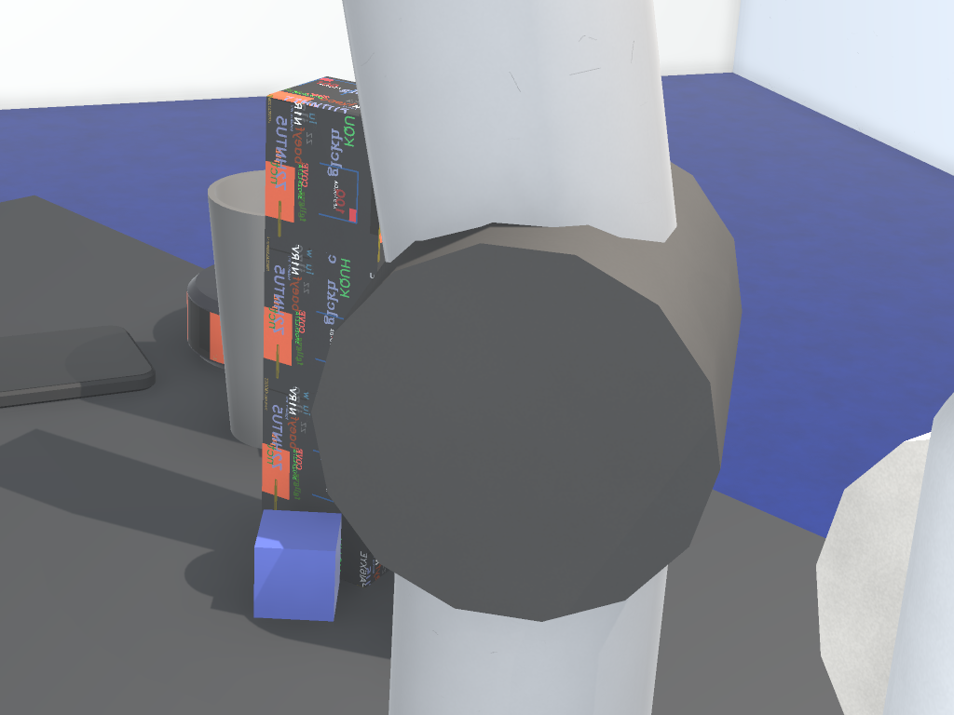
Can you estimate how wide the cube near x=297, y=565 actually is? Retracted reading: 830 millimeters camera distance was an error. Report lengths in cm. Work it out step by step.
Distance from the camera: about 66.0 cm
Edge pixels: (254, 563), (339, 567)
Apparent size = sqrt((339 - 254)^2 + (567 - 563)^2) = 85 px
Focal length: about 1790 px
Actual size = distance from the camera * apparent size / focal length = 66.0 * 85 / 1790 = 3.1 cm
